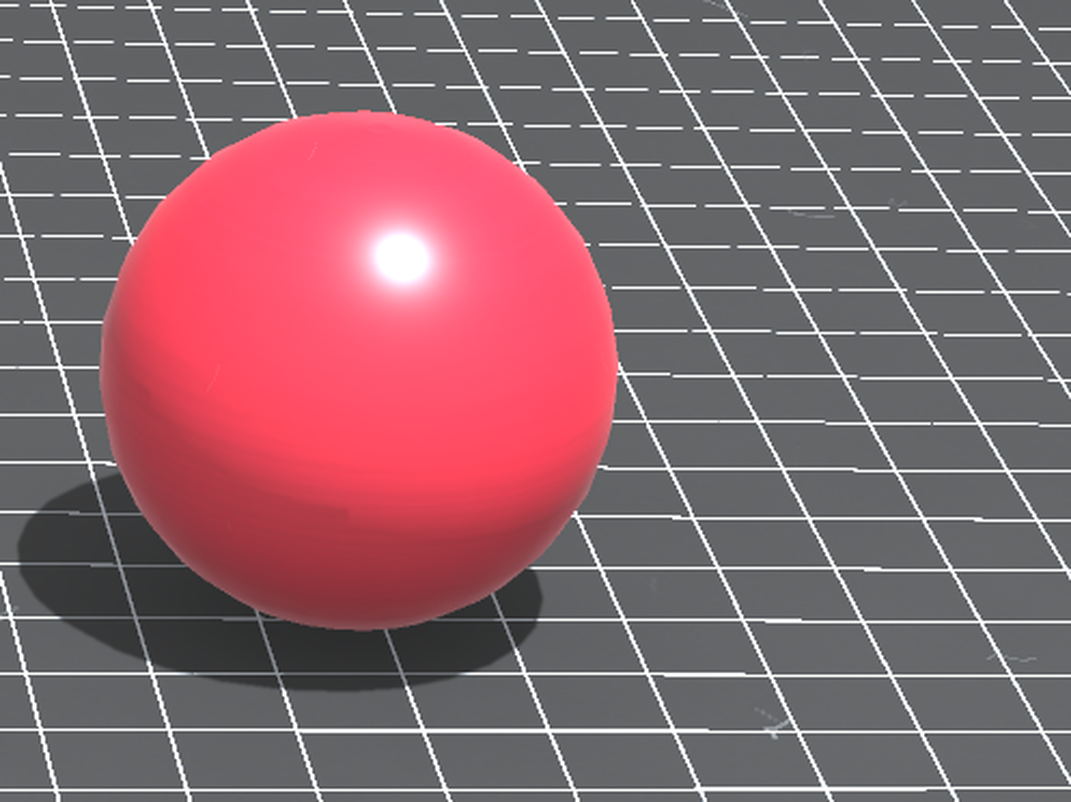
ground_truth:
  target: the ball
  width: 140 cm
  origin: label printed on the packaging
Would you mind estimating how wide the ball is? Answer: About 5.6 cm, going by the photo. Is 140 cm a typo?
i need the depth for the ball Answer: 69.7 cm
